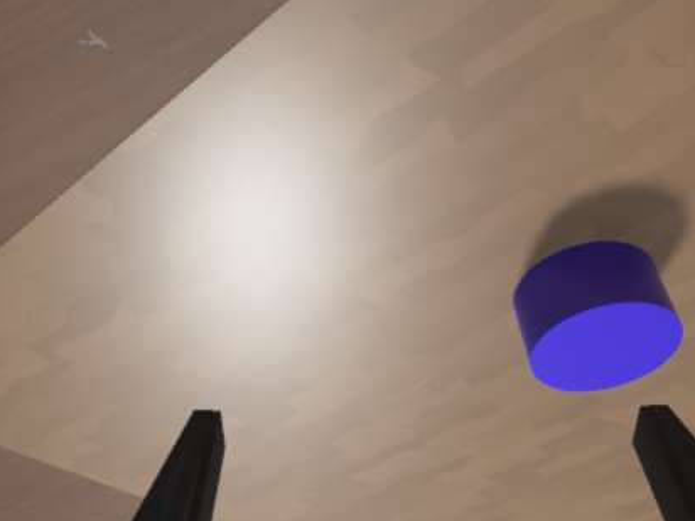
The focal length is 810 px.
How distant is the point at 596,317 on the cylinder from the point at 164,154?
4.5 inches

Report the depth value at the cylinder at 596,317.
8.2 inches

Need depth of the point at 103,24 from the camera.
6.2 inches

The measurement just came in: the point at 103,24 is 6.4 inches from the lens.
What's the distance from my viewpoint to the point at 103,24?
6.4 inches

